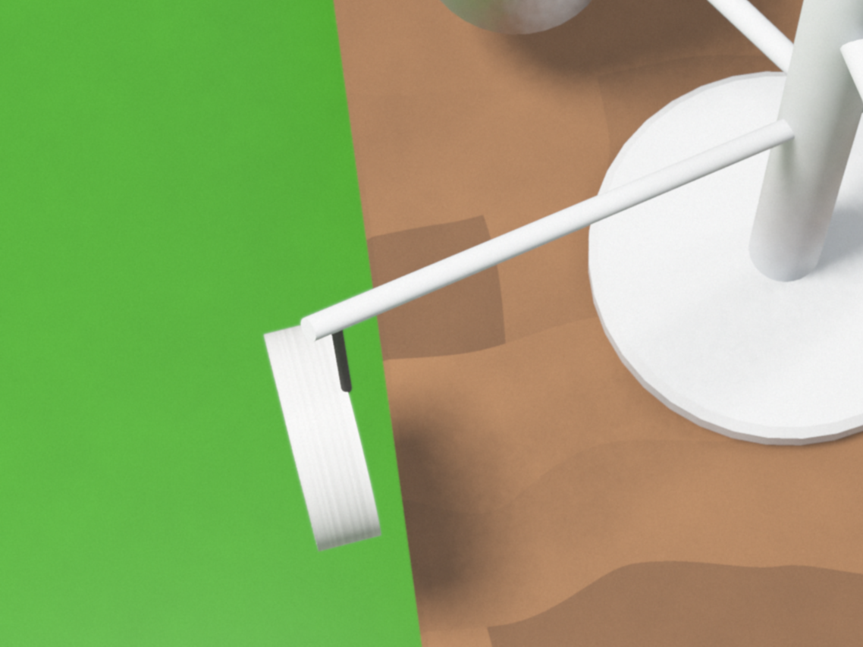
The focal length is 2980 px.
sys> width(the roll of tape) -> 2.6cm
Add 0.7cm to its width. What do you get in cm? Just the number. 3.3
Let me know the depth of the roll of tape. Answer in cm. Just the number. 115.2
